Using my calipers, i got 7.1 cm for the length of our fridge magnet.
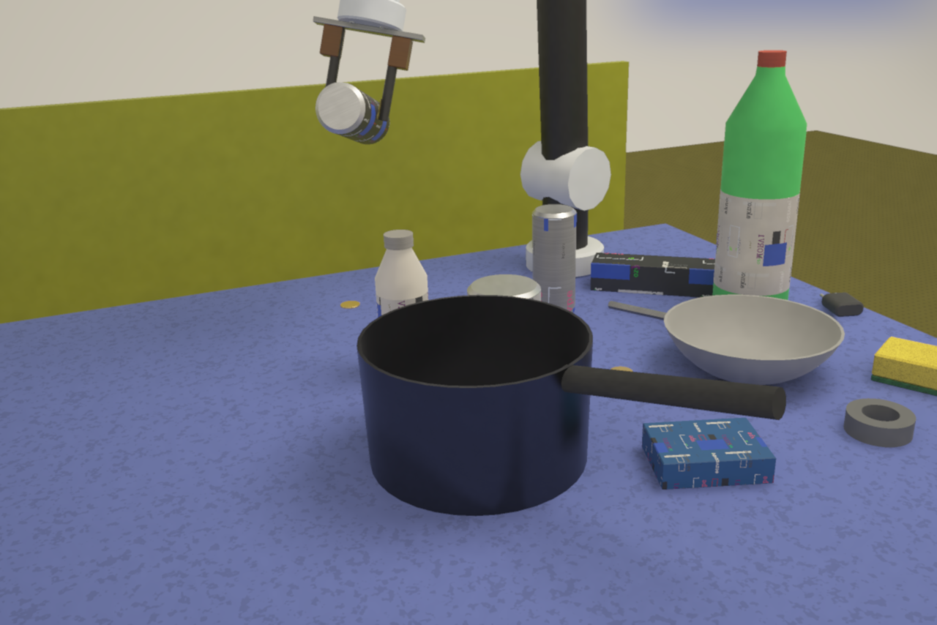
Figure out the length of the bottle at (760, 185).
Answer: approximately 27.4 cm
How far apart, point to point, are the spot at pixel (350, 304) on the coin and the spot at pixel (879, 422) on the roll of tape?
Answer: approximately 64.6 cm
